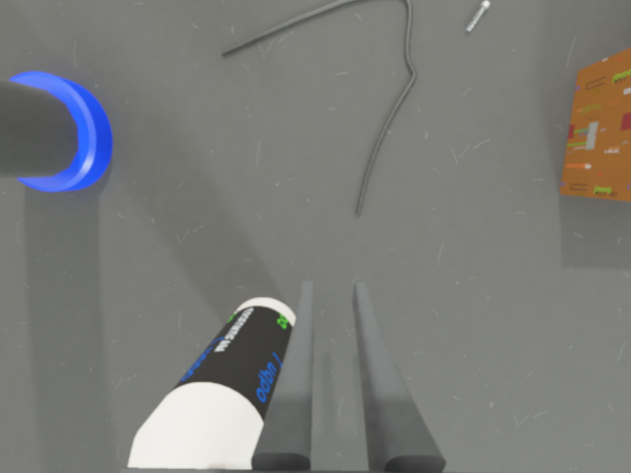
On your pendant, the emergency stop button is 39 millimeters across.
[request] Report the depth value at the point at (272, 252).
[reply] The depth is 262 millimeters.
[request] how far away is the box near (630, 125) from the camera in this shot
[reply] Somewhere near 169 millimeters.
